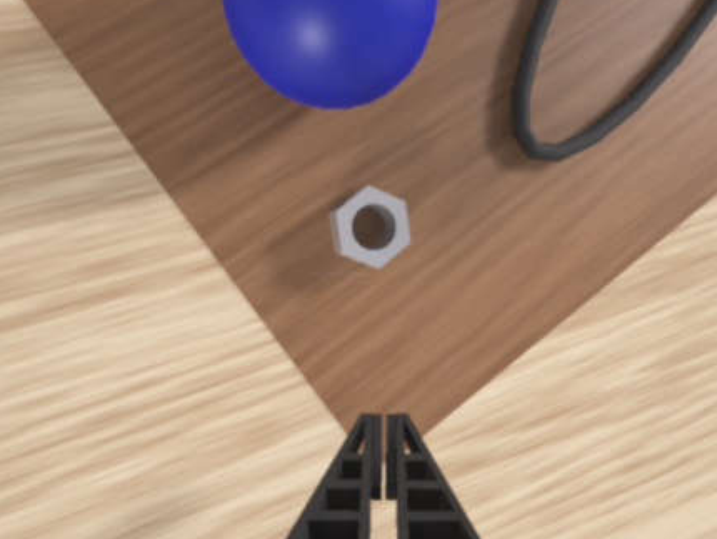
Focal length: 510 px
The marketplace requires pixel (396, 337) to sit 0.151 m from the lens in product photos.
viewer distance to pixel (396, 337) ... 0.15 m.
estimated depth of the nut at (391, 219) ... 0.14 m.
